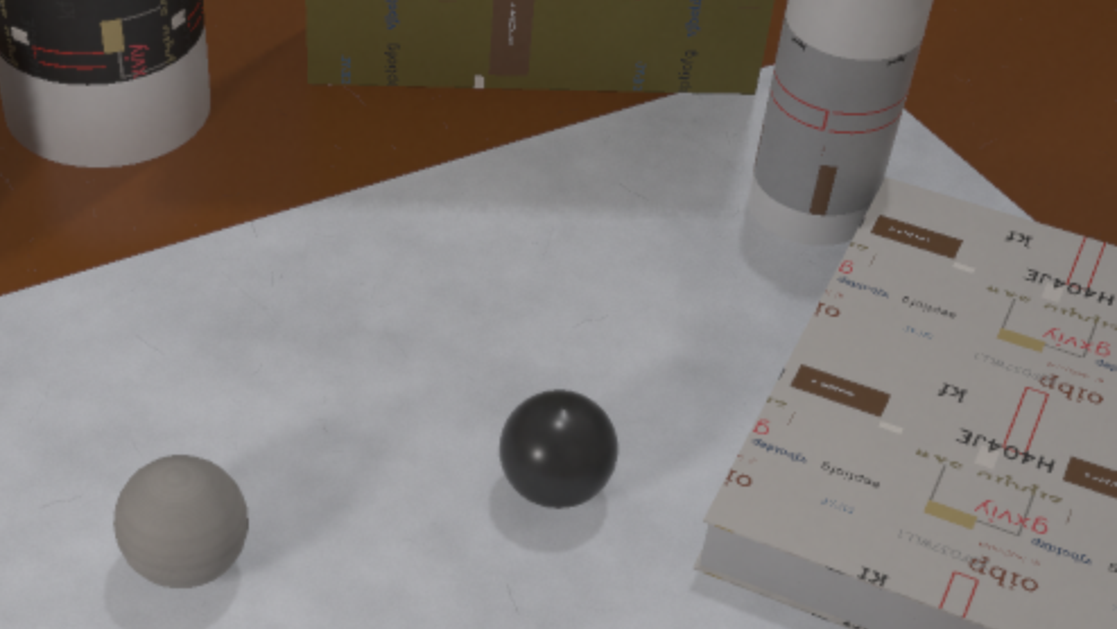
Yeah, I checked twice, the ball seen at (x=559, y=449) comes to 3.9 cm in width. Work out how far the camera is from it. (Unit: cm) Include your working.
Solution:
Real size ≈ 3.9 cm (given)
Edges: (517, 407), (600, 490)
Apparent size = √((600 − 517)² + (490 − 407)²) = 117 px
Focal length ≈ 1740 px
Distance = focal length × real size ÷ apparent size = 1740 × 3.9 ÷ 117 = 58.0 cm
